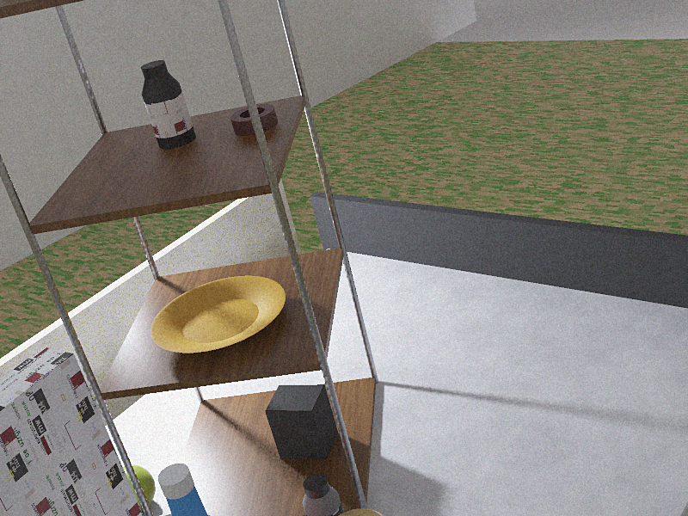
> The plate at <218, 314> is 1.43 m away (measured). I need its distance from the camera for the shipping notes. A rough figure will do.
1.43 m
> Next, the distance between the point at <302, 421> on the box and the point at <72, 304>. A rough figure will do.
About 3.14 m
